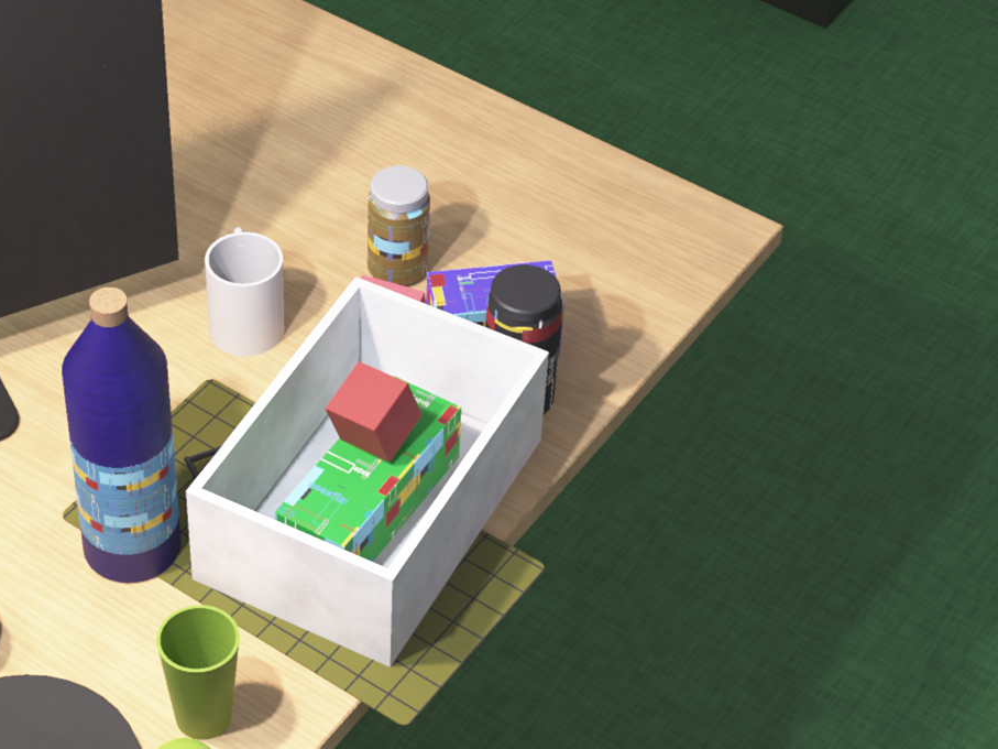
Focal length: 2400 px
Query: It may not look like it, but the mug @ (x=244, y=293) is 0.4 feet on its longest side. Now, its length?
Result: 0.4 feet.
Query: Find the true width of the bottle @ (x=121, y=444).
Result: 0.3 feet wide.
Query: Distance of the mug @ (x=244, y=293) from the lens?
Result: Depth: 7.5 feet.
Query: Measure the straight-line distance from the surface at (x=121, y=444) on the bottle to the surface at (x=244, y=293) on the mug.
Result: I get 1 foot.
